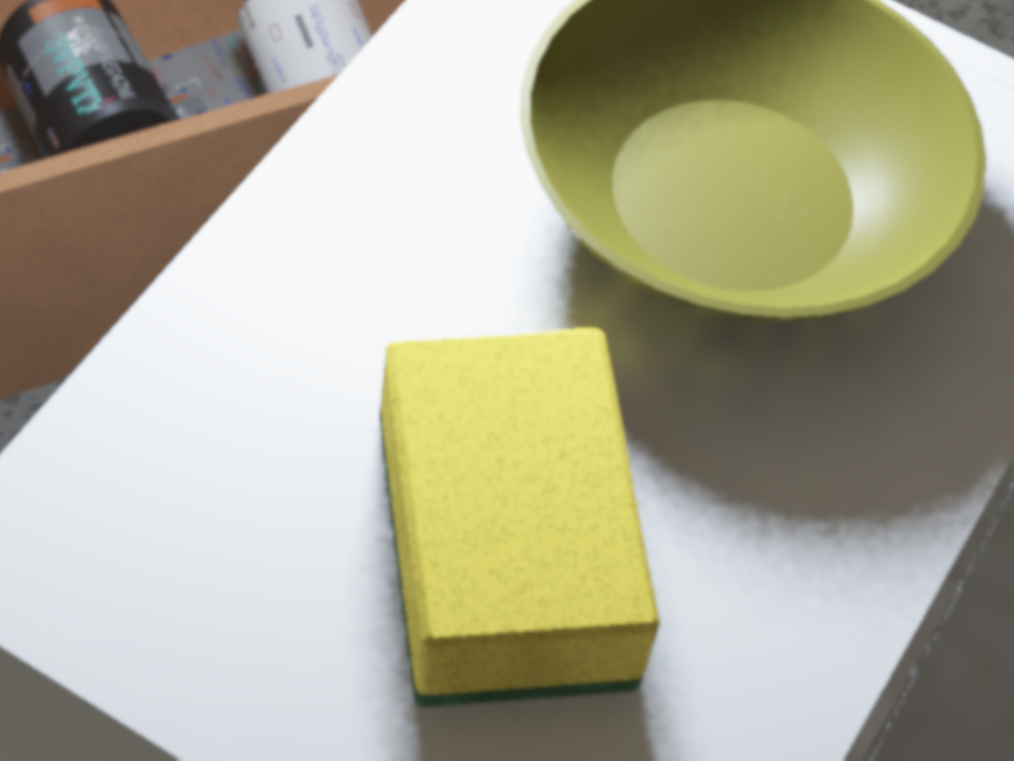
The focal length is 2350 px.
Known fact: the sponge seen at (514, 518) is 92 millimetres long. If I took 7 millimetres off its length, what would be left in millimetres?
85 millimetres
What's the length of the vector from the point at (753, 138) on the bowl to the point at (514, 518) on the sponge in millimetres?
roughly 171 millimetres
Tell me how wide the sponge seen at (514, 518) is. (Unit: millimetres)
roughly 60 millimetres
